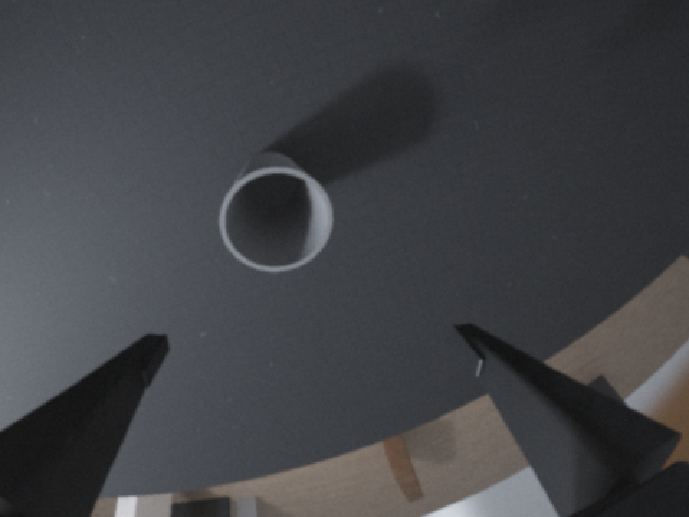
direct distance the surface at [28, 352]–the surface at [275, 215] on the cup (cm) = 34.7
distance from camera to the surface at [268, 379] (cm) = 37.8
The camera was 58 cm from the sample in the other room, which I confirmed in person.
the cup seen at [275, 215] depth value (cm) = 26.4
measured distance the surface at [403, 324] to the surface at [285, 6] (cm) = 32
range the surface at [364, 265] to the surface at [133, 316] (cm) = 22.8
